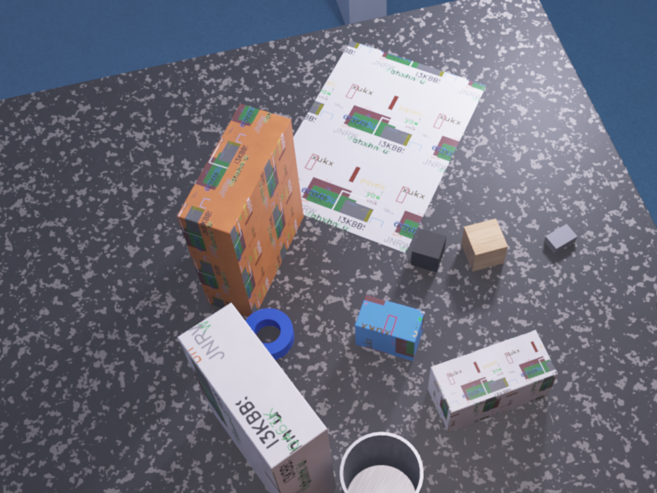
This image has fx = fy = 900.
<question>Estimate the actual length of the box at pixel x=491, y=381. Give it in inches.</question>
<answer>5.5</answer>
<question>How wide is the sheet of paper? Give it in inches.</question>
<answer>8.2</answer>
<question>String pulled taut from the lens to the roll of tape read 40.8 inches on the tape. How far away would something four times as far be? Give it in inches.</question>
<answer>163.2</answer>
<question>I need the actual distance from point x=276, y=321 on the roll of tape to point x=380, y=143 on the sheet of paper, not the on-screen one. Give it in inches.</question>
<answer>11.5</answer>
